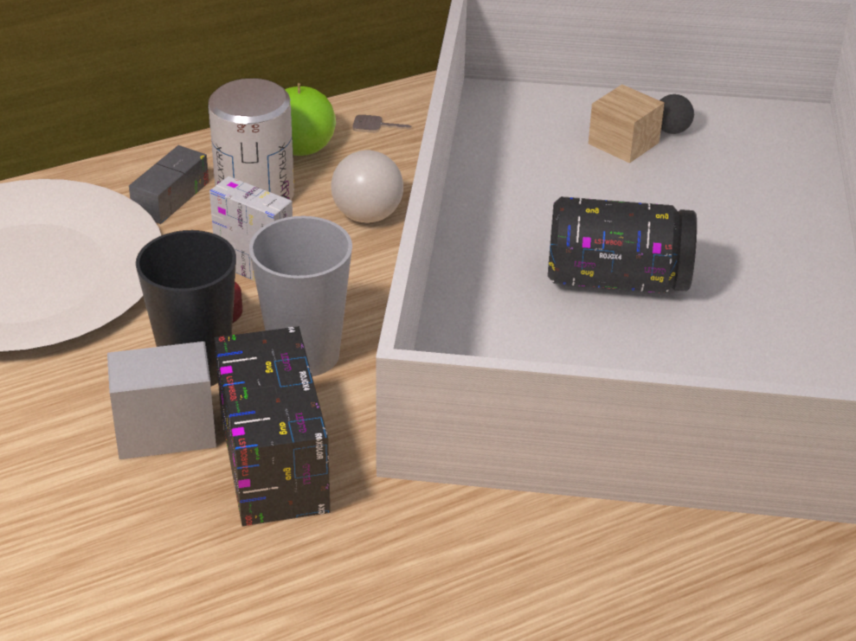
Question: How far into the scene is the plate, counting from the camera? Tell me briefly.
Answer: Somewhere near 139.6 cm.

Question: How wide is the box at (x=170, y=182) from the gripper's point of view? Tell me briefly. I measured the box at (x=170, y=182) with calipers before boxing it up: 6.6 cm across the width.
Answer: 6.6 cm, as you mentioned.

